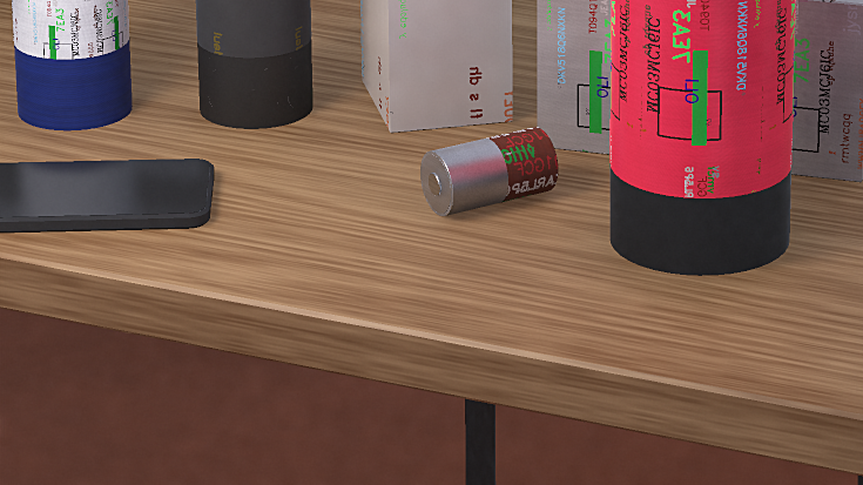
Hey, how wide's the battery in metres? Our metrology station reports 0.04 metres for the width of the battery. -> 0.04
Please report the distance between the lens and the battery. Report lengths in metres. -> 2.17
